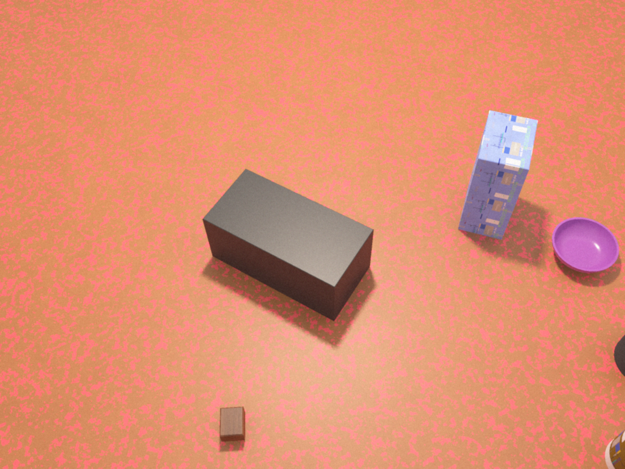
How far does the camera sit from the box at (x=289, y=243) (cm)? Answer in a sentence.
Measured from the camera, the box at (x=289, y=243) is 86.6 centimeters away.
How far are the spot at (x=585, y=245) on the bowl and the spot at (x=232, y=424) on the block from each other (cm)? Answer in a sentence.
The Euclidean distance from the spot at (x=585, y=245) on the bowl to the spot at (x=232, y=424) on the block measures 56.9 centimeters.
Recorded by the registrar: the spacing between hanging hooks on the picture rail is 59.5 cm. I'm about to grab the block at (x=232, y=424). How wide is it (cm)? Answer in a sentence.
For the block at (x=232, y=424), the width is 3.1 centimeters.
